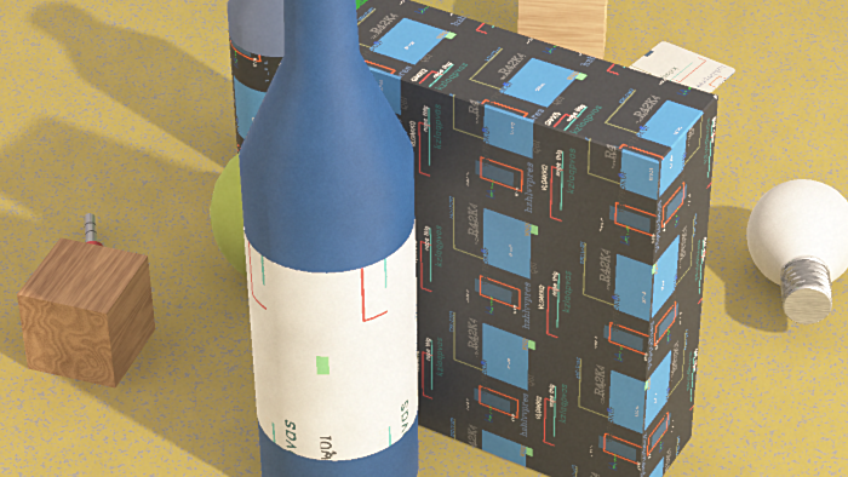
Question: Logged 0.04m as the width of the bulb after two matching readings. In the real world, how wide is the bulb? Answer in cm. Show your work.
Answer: Real size = 4.0 cm (given)
Answer: 4.0 cm
